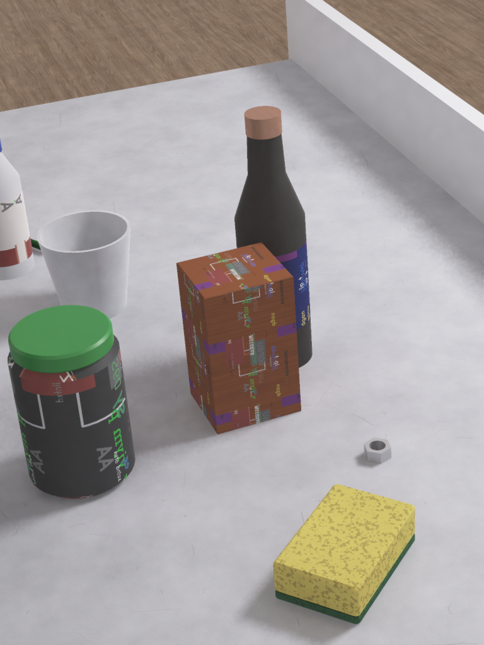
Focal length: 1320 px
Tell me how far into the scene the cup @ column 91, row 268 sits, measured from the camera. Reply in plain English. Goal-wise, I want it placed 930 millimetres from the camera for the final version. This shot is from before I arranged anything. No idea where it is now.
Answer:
Close to 1218 millimetres.
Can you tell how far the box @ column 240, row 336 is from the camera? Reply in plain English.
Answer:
Roughly 1047 millimetres.
